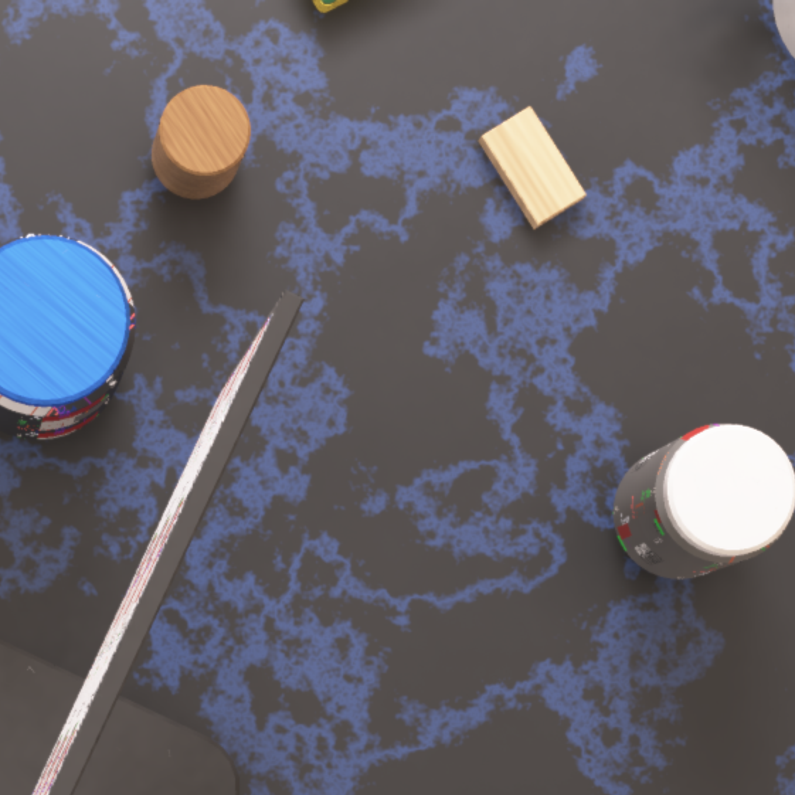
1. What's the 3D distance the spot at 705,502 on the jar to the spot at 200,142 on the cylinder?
About 0.28 m
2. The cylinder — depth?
About 1.98 m
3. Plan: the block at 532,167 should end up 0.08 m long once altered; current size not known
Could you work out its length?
About 0.05 m
